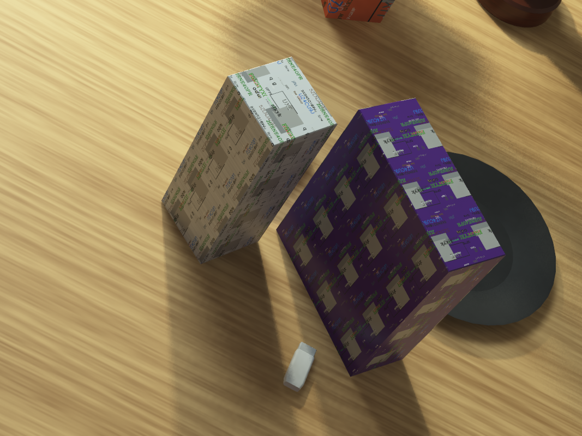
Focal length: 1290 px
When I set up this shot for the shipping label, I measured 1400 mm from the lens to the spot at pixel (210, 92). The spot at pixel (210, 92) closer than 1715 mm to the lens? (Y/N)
Y.

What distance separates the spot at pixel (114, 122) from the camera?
1332 mm.

